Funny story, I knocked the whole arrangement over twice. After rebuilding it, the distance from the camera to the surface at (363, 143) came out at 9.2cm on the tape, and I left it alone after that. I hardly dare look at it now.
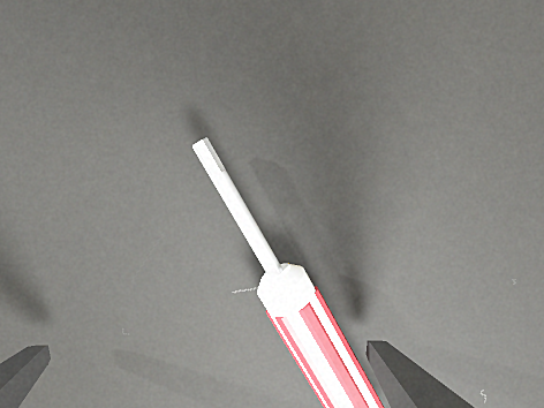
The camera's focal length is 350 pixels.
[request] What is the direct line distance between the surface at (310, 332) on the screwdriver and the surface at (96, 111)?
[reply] 7.6cm
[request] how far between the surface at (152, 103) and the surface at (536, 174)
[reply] 10cm
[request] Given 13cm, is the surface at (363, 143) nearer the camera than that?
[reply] yes
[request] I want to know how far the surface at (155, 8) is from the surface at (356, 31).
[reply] 4.7cm
